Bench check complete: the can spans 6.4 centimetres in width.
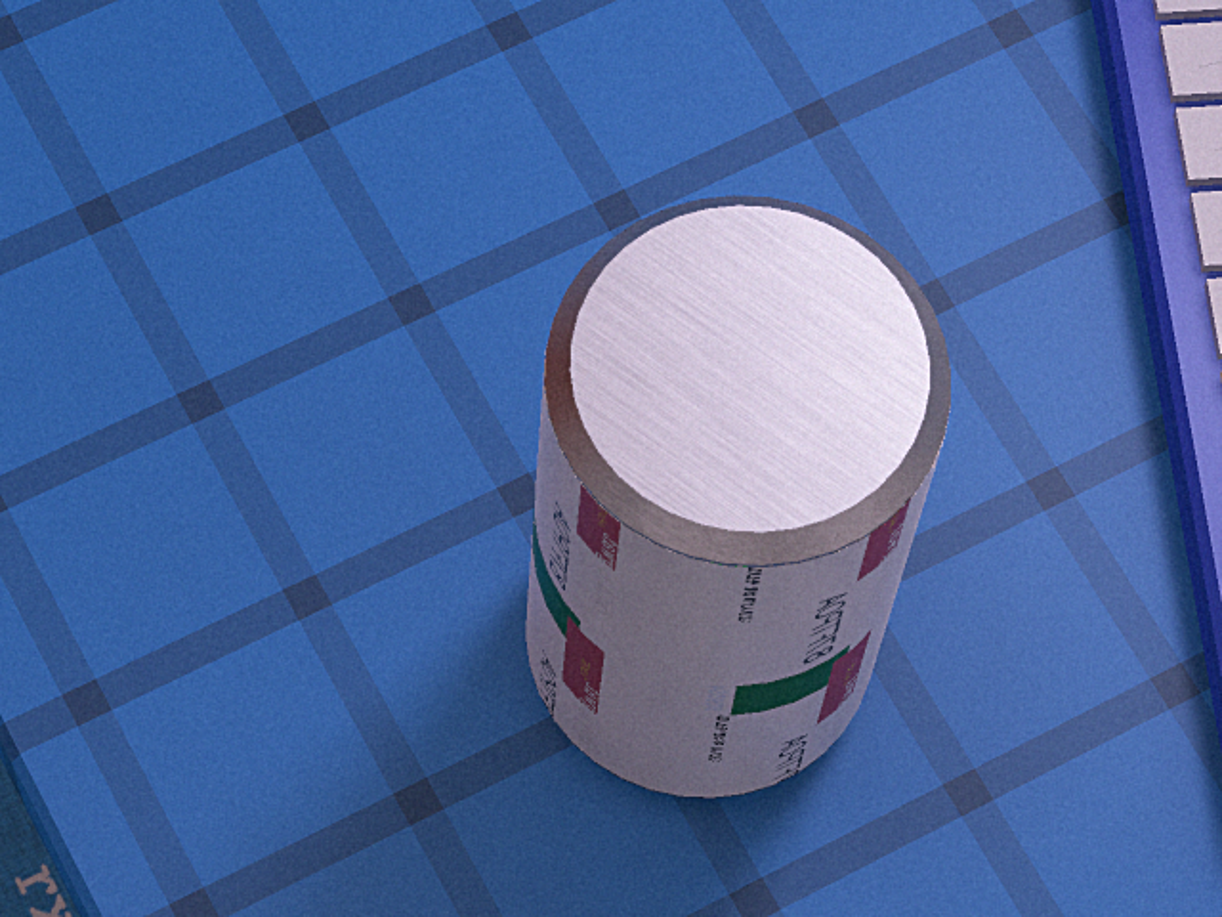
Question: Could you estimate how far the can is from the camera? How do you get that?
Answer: Real size ≈ 6.4 cm (as stated)
Endpoints: (537, 483), (920, 511)
Size in the image = √((920 − 537)² + (511 − 483)²) = 384 px
Focal length ≈ 3770 px
Depth = focal length × real size ÷ size in the image = 3770 × 6.4 ÷ 384 = 62.8 cm
